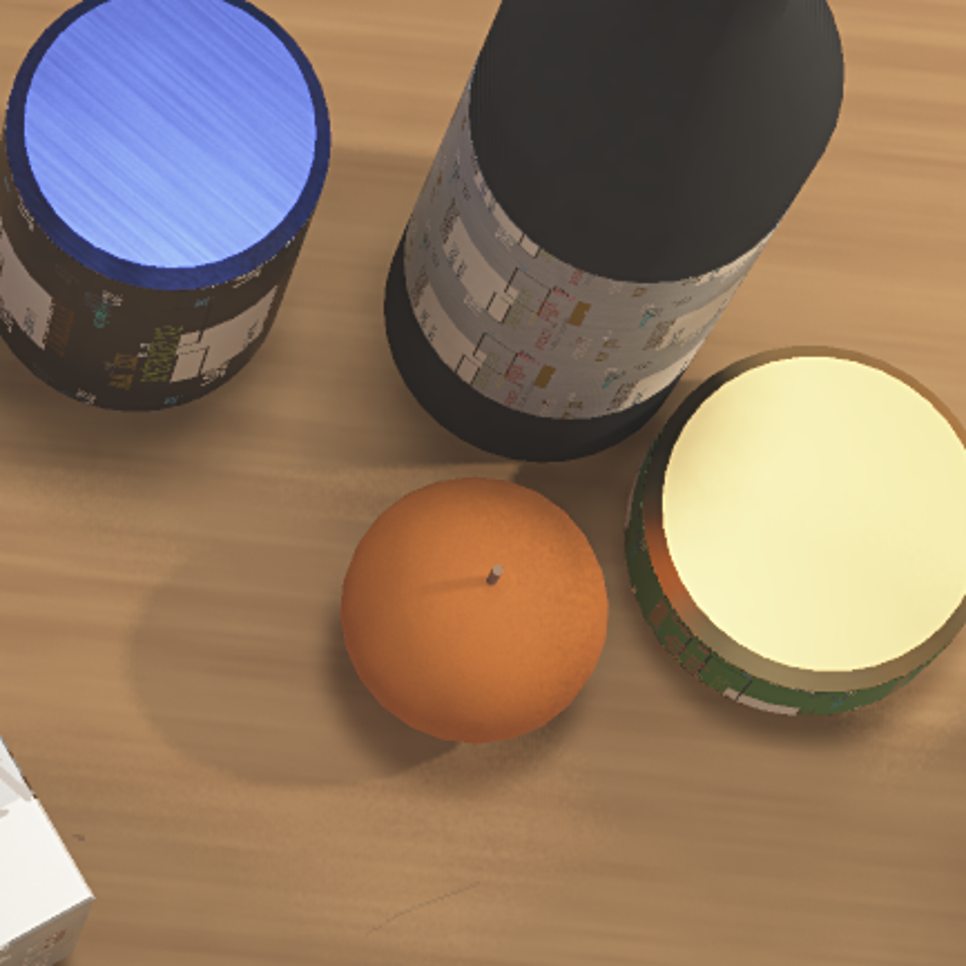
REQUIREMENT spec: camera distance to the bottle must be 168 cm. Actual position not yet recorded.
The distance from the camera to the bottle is 115 cm.
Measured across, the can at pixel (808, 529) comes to 8 cm.
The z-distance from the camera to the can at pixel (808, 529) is 131 cm.
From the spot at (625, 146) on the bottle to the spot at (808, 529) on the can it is 19 cm.
